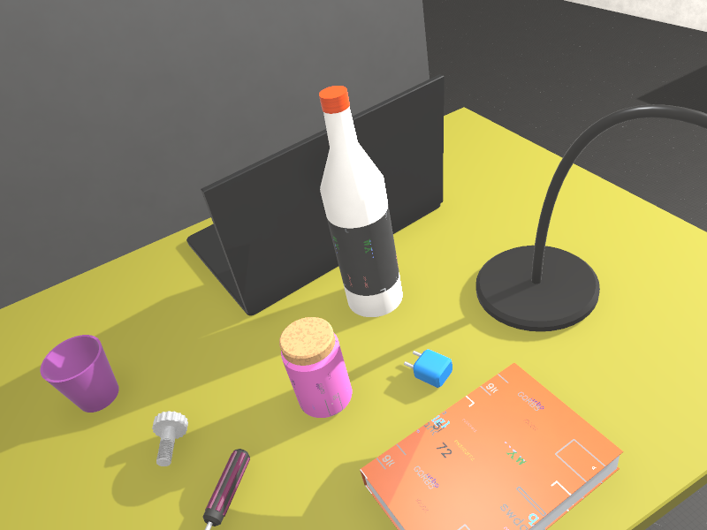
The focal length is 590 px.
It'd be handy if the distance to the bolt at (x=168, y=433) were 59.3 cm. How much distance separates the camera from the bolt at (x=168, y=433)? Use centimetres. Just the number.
66.2

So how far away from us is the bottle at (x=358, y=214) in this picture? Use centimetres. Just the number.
67.2

